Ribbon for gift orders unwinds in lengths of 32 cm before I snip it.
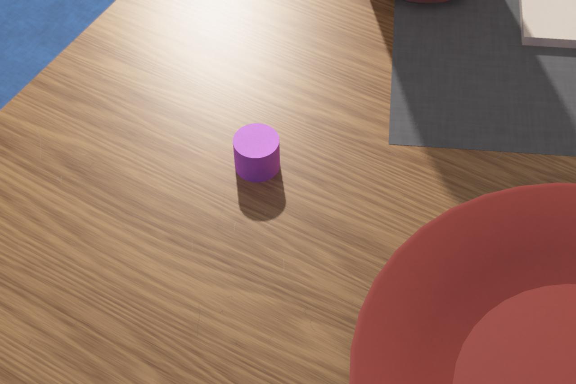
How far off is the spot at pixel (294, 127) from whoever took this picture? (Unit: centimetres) It's 53.7 cm away.
